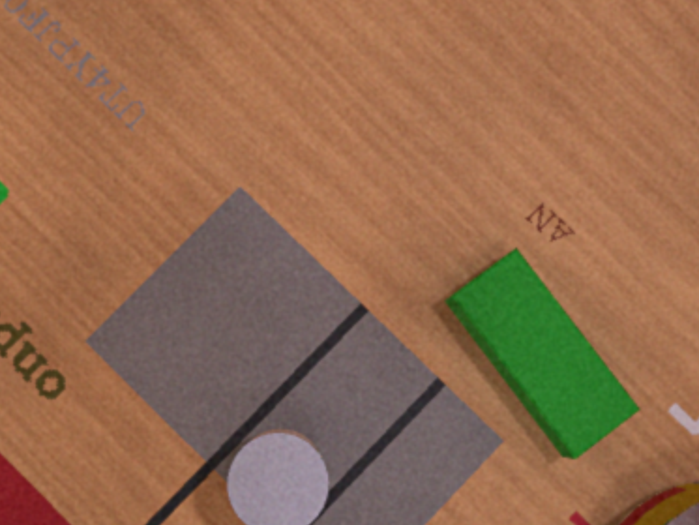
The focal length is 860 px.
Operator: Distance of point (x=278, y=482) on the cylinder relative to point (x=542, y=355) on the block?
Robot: 3.5 inches
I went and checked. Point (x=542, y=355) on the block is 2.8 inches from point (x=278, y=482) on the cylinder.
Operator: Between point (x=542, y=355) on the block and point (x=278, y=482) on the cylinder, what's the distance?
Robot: 2.8 inches
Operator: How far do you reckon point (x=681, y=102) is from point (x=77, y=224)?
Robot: 6.3 inches
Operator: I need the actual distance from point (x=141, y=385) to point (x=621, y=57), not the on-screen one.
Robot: 5.9 inches
